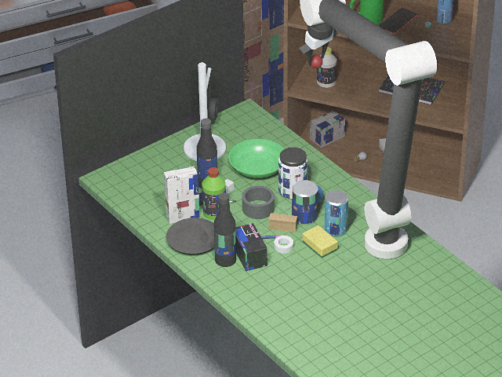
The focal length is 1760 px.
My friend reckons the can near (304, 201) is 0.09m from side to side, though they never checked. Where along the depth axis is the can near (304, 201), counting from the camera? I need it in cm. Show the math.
Actual size ≈ 7.1 cm
Endpoints: (292, 202), (317, 202)
Size in the image = 317 - 292 = 25 px
Depth = focal length * actual size / size in the image = 1760 * 7.1 / 25 = 499.8 cm
